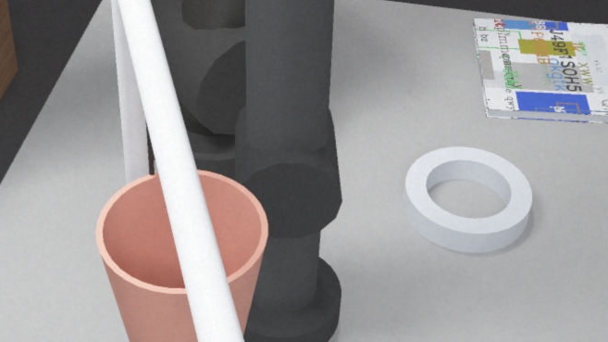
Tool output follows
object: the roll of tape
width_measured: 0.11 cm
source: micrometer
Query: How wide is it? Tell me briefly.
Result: Roughly 0.109 m. The 0.11 cm figure must have the wrong number or unit.
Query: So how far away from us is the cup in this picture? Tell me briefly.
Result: 0.551 m, roughly.
